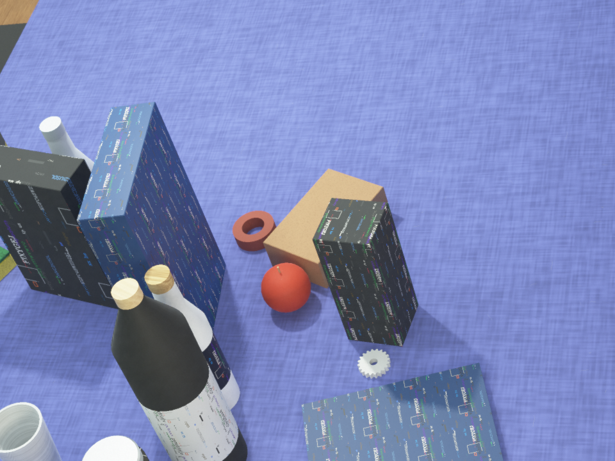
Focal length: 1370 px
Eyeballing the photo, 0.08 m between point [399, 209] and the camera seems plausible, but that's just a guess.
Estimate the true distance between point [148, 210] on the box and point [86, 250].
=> 0.21 m
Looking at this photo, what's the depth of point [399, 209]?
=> 1.86 m
